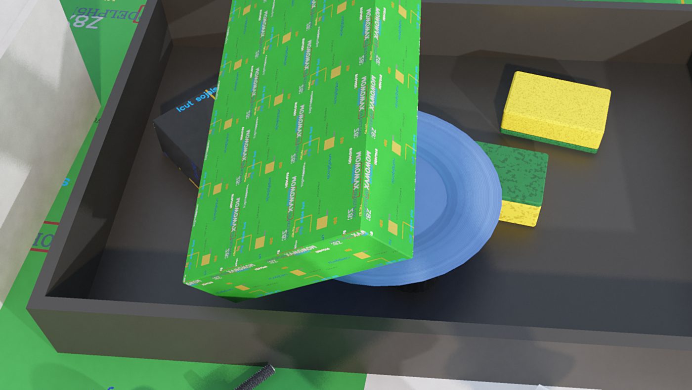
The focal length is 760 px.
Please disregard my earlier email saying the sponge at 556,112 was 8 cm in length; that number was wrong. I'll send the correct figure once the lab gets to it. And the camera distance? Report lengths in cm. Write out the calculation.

Actual size ≈ 9.7 cm
Edge pixels: (506, 102), (605, 122)
Size in pixels = √((605 − 506)² + (122 − 102)²) = 101 px
Distance = focal length × actual size / size in pixels = 760 × 9.7 / 101 = 73.0 cm
